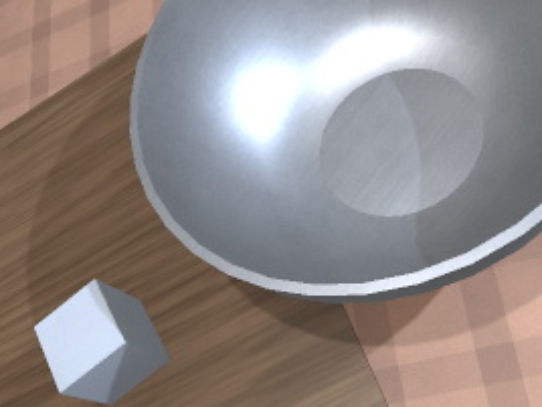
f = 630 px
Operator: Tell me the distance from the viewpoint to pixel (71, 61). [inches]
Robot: about 13.2 in
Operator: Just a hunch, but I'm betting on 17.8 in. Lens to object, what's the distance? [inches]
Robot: about 13.2 in
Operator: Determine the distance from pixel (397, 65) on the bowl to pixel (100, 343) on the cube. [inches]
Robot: about 5.9 in
